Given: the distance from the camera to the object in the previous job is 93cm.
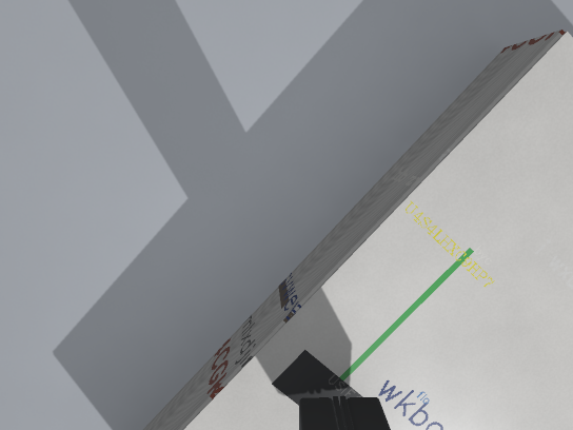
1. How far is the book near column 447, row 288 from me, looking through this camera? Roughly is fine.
13cm
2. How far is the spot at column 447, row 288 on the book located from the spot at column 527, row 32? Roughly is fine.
9cm
